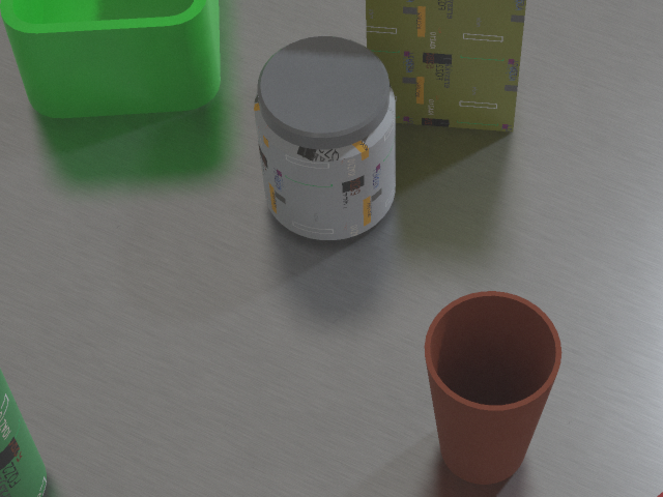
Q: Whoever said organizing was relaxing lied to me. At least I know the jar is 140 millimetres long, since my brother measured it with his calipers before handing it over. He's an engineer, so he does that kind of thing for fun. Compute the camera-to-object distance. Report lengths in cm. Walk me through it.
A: Real size = 14.0 cm, as given
Endpoints: (324, 36), (324, 239)
Size in the image = 239 − 36 = 203 px
Focal length ≈ 1510 px
Depth = focal length × real size ÷ size in the image = 1510 × 14.0 ÷ 203 = 104.1 cm
